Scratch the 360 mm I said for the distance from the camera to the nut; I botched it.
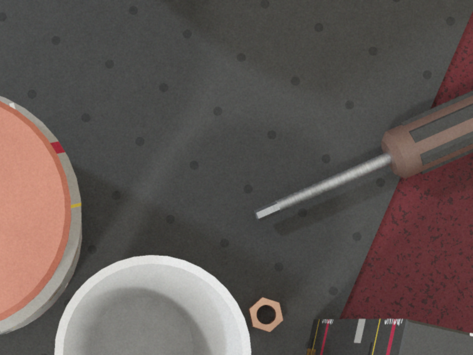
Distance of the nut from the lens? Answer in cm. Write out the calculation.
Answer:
Real size ≈ 1.5 cm
Edge pixels: (248, 309), (282, 320)
Size in the image = √((282 - 248)² + (320 - 309)²) = 36 px
Focal length ≈ 1620 px
Distance = focal length · real size / size in the image = 1620 · 1.5 / 36 = 67.5 cm
